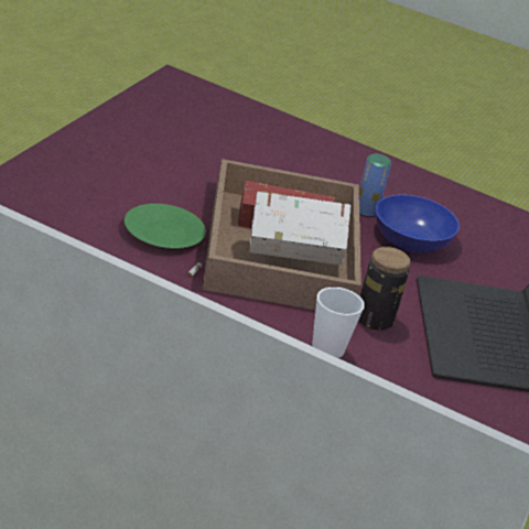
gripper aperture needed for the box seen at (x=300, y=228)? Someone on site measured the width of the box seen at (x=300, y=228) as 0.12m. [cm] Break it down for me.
Physical size ≈ 12.0 cm (given)
There's nothing to calculate: the width is 12.0 cm.
